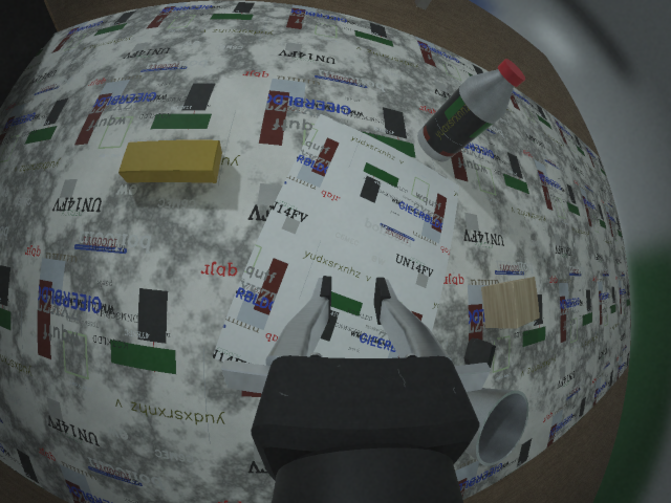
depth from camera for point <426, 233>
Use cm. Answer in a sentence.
Measured from the camera, point <426, 233> is 30 cm away.
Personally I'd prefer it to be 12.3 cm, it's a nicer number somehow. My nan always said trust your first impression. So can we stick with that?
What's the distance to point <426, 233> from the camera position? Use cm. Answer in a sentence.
Relative to the camera, point <426, 233> sits at a depth of 30 cm.
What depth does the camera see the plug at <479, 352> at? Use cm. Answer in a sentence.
The z-distance from the camera to the plug at <479, 352> is 27.5 cm.
